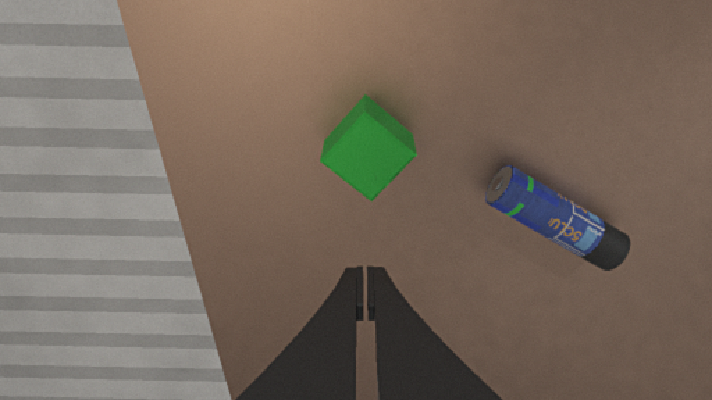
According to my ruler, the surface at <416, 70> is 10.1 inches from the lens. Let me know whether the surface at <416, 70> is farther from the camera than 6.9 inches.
yes
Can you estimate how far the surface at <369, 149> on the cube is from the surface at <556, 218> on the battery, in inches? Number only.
3.7
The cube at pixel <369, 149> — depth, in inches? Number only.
9.5
